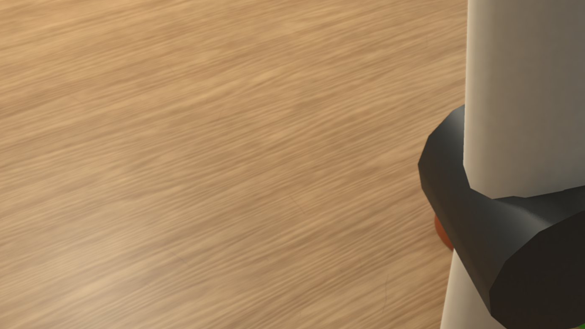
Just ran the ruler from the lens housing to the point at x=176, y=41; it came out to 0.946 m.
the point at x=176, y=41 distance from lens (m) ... 0.946
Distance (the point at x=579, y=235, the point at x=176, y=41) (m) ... 0.764
